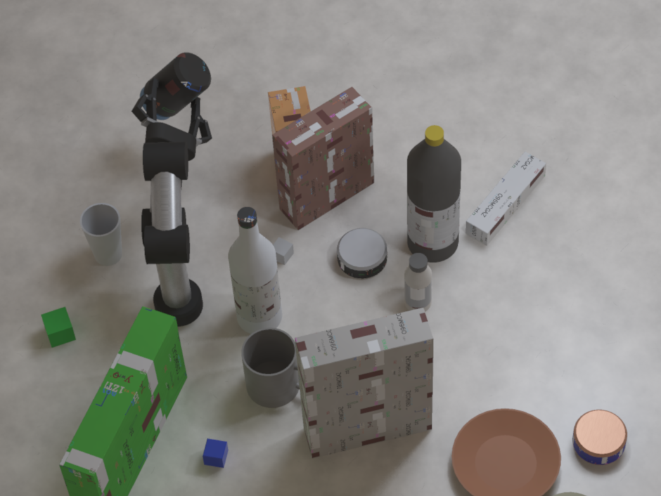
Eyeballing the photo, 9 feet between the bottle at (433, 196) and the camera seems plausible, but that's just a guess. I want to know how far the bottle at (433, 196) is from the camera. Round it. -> 10 feet
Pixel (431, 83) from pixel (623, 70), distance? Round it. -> 1 foot
